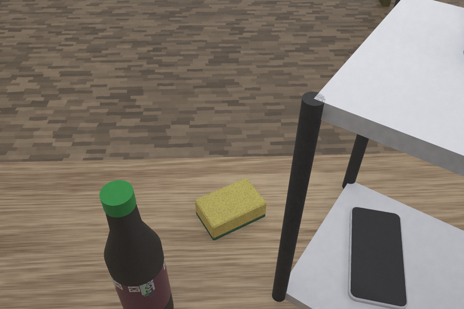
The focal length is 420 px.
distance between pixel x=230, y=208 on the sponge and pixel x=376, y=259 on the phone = 211 mm
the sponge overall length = 96 mm
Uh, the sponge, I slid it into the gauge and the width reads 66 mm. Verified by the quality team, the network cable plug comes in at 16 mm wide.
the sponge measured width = 66 mm
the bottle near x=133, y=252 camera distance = 415 mm
